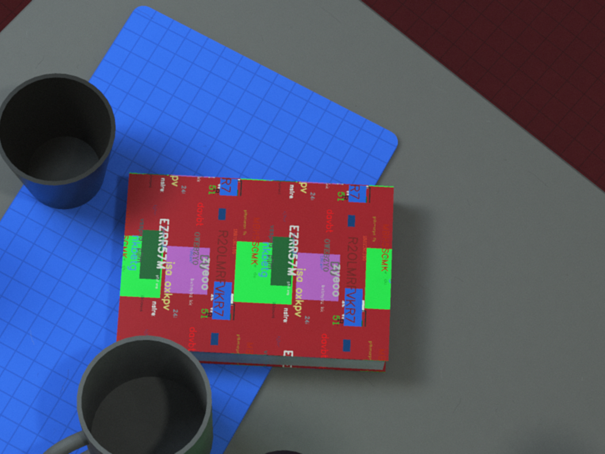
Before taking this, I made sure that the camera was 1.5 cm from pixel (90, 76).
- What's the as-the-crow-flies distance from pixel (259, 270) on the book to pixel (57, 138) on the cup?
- 0.18 m
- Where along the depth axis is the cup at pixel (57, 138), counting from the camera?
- 1.44 m
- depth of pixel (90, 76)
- I think there's been a mix-up: it looks like 1.47 m, not 1.5 cm.
